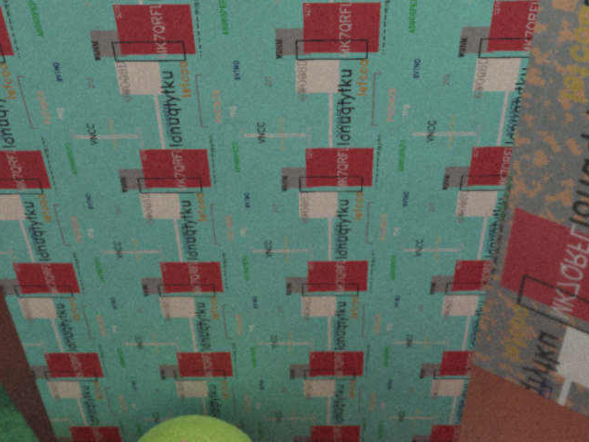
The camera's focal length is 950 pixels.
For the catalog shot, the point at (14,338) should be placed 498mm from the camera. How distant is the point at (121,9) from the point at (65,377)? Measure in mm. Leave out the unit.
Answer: 187
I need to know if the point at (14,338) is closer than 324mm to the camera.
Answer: No
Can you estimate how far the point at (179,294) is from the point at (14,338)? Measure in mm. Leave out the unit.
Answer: 164
